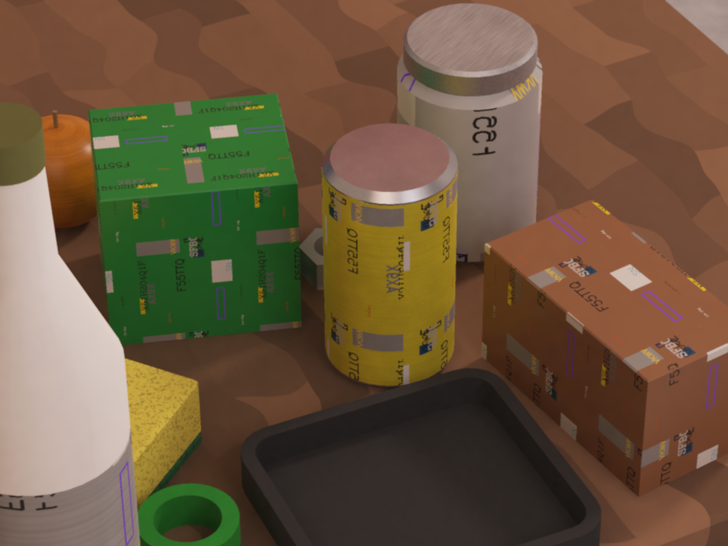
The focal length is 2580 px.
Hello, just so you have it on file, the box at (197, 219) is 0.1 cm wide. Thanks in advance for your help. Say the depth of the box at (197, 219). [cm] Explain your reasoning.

0.1 cm can't be right, so I'll go by the picture.
Physical size ≈ 10.0 cm
Edge pixels: (98, 228), (298, 210)
Size in the image = √((298 - 98)² + (228 - 210)²) = 201 px
Distance from the camera = focal length × physical size / size in the image = 2580 × 10.0 / 201 = 128.4 cm
